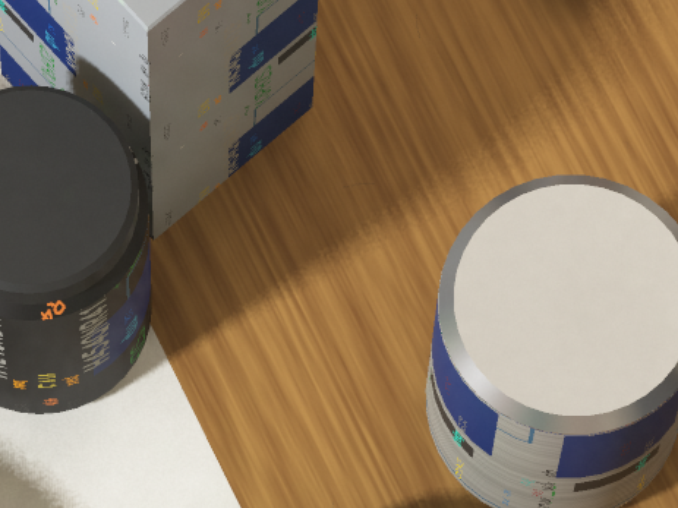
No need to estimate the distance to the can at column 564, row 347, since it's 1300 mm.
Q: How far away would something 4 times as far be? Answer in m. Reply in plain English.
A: Going by the figure you gave, it's 5.2 metres.
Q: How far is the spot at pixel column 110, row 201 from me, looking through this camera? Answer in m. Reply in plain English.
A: The depth at the spot at pixel column 110, row 201 is 1.29 metres.
